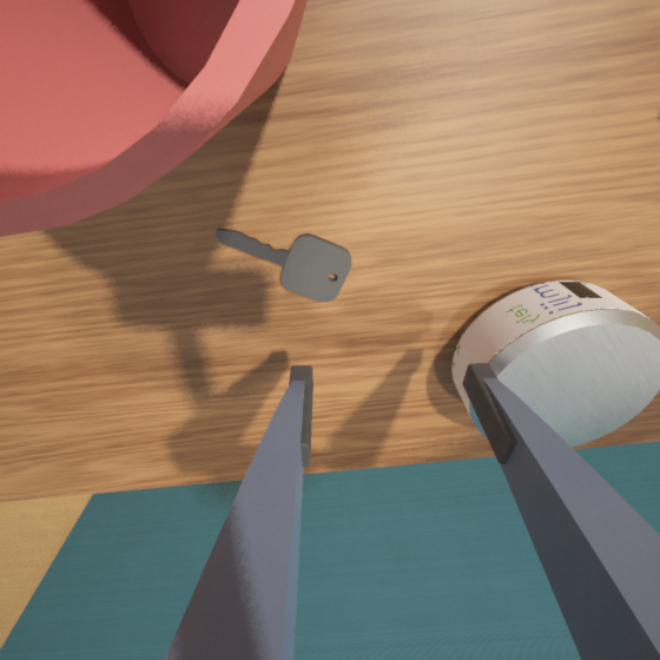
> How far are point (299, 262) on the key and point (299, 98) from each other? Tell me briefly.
Around 5.9 cm.
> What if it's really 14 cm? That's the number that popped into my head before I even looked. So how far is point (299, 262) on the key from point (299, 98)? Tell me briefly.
About 5.9 cm, straight-line.
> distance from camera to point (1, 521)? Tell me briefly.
Maybe 190.1 cm.
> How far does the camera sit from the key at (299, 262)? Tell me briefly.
Somewhere near 14.5 cm.
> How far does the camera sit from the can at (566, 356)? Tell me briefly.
Somewhere near 13.6 cm.
